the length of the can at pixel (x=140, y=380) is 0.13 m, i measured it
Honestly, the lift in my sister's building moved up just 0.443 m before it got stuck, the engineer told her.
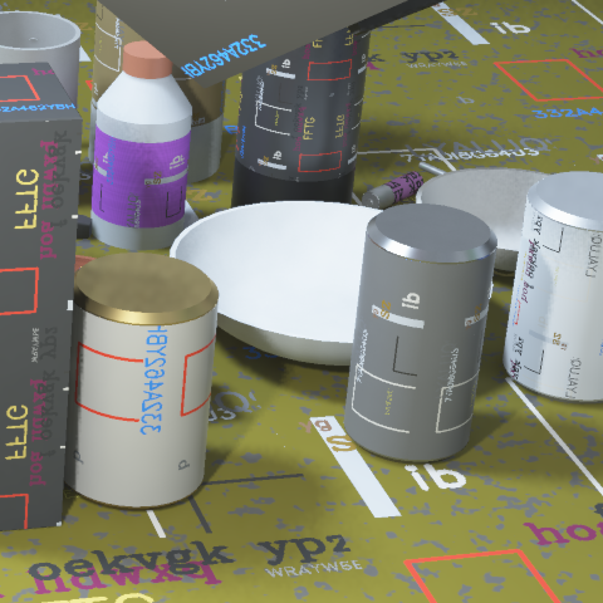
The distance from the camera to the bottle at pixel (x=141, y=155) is 1.401 m.
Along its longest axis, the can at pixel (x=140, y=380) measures 0.13 m.
